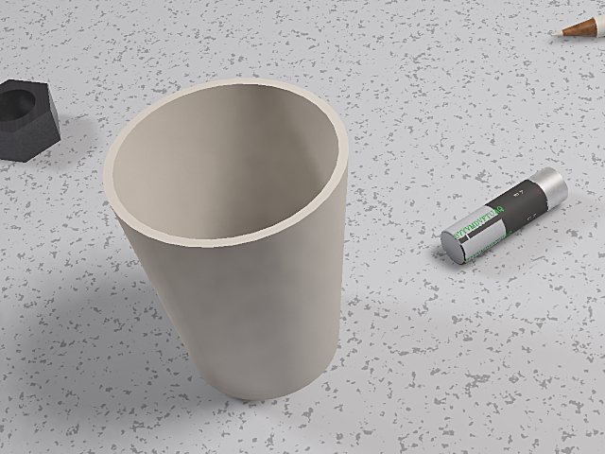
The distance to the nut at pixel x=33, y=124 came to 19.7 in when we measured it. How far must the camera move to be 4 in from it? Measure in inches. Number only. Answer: 15.7
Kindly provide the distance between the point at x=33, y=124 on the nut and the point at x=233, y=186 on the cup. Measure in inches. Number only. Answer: 5
